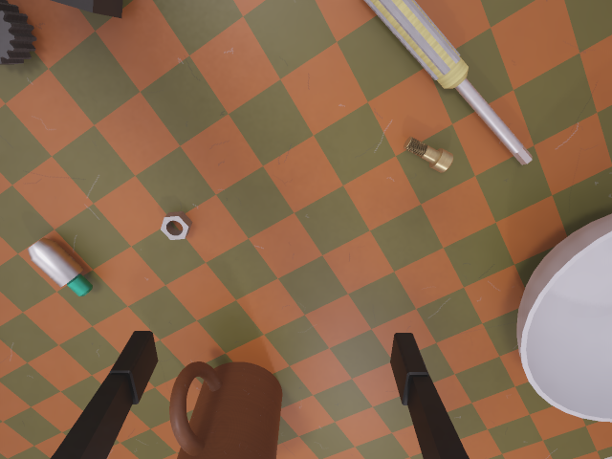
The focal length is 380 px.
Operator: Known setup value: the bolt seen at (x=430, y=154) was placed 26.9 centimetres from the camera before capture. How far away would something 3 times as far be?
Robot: That comes to 80.7 centimetres.
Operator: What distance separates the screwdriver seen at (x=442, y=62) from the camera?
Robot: It's 23.7 centimetres away.
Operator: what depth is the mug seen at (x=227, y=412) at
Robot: It's 31.6 centimetres away.
